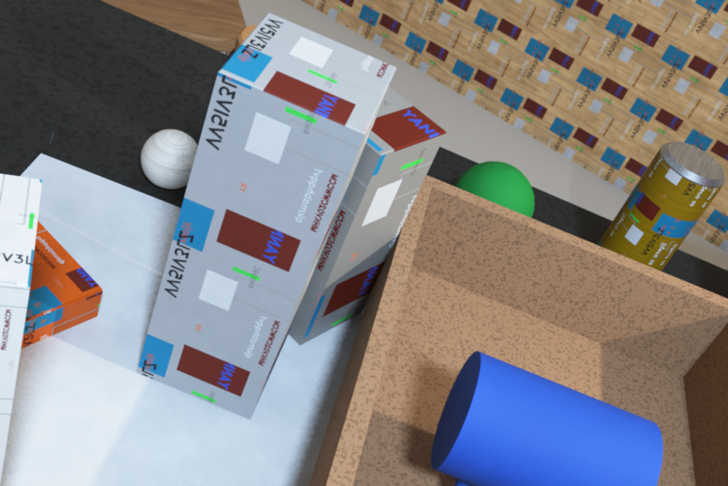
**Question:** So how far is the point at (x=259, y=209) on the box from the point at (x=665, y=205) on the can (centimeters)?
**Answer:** 36.2 cm

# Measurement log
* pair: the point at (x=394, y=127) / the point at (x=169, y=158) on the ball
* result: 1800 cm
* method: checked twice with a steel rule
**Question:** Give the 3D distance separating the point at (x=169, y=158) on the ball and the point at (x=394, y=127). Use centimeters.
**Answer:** I think there's been a mix-up: it looks like 19.1 cm, not 1800 cm.

